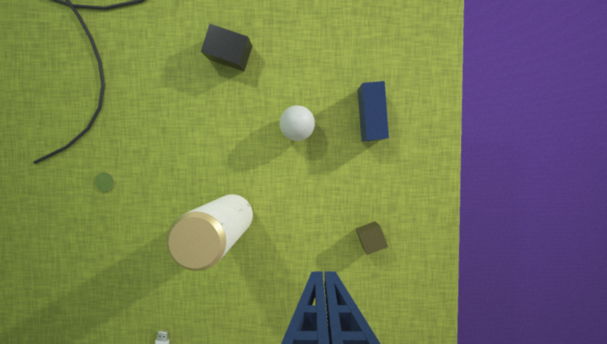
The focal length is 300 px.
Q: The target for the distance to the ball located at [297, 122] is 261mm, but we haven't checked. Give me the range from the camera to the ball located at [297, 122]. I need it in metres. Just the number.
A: 0.343
